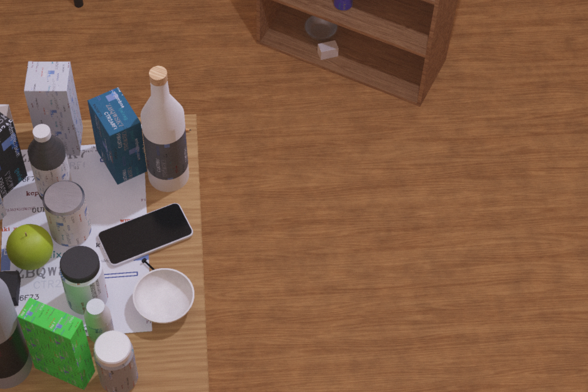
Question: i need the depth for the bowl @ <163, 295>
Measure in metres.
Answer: 2.12

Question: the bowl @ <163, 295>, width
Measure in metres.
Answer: 0.11

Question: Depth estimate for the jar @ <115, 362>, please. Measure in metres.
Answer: 1.92

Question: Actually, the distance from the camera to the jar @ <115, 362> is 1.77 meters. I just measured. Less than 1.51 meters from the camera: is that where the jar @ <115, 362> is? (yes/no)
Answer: no

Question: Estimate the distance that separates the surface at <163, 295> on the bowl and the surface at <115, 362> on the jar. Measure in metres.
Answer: 0.2

